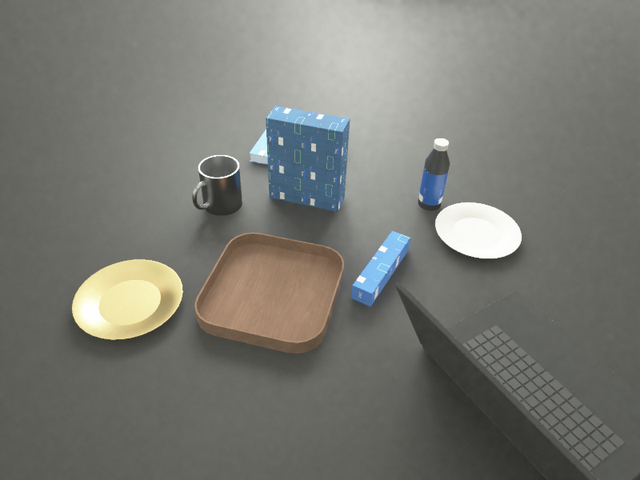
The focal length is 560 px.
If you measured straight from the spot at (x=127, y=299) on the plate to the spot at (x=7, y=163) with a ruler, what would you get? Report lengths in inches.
~23 inches
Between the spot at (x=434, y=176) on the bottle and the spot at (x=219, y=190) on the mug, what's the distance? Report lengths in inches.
~18 inches
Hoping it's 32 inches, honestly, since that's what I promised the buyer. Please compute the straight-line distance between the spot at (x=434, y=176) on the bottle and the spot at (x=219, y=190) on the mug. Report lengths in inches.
~18 inches
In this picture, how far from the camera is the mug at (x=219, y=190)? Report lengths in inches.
~46 inches
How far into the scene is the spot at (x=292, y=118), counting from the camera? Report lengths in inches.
~45 inches
